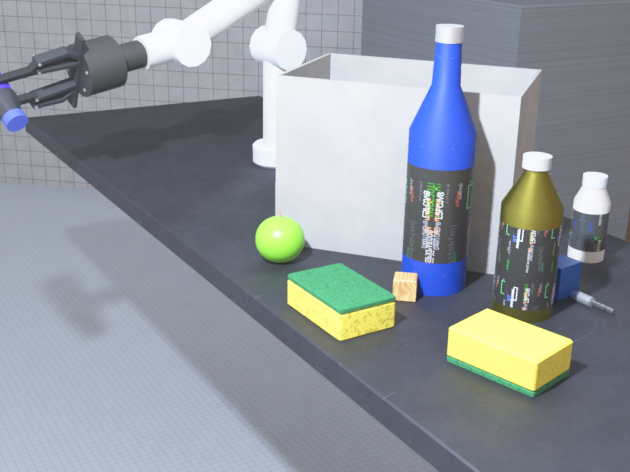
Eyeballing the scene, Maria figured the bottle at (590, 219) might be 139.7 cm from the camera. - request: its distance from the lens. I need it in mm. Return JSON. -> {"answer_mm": 1135}
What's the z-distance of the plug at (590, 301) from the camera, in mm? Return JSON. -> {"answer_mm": 1022}
